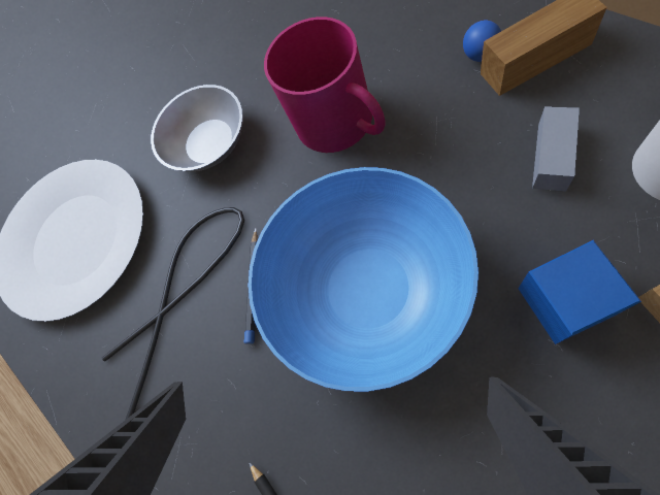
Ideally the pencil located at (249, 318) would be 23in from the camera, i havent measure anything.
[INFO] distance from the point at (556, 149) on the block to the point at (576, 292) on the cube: 5.6in
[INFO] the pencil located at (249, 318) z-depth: 16.8in
